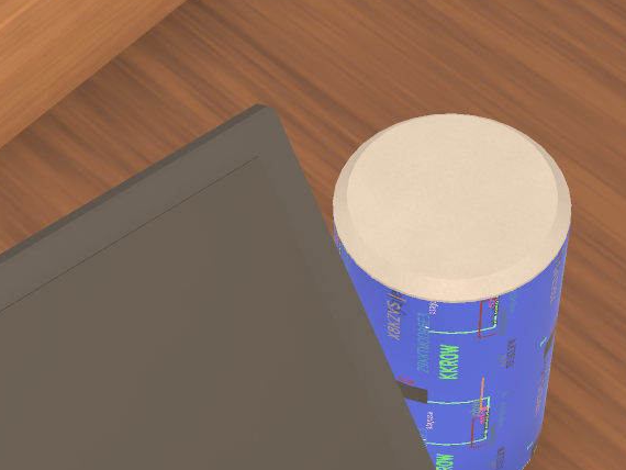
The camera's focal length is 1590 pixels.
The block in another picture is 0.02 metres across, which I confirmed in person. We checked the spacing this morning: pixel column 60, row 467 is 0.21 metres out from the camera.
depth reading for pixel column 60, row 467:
0.21 metres
